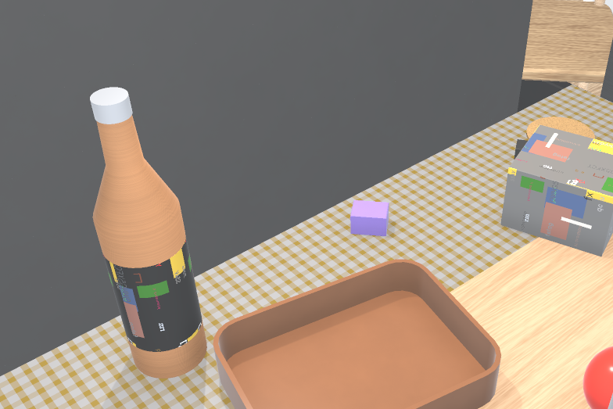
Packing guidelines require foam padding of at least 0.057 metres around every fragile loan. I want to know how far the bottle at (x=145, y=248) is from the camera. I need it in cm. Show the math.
Physical size ≈ 7.3 cm
Endpoints: (100, 243), (182, 220)
Size in the image = √((182 − 100)² + (243 − 220)²) = 85 px
Focal length ≈ 770 px
Distance = focal length × physical size ÷ size in the image = 770 × 7.3 ÷ 85 = 66.1 cm
